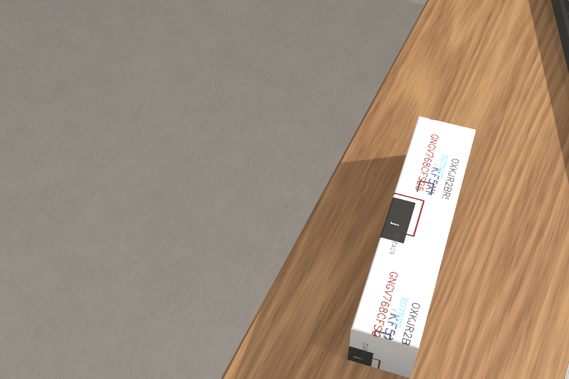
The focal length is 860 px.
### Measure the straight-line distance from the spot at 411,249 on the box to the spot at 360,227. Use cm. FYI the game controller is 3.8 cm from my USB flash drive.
About 6.8 cm

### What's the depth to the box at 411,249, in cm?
About 53.5 cm

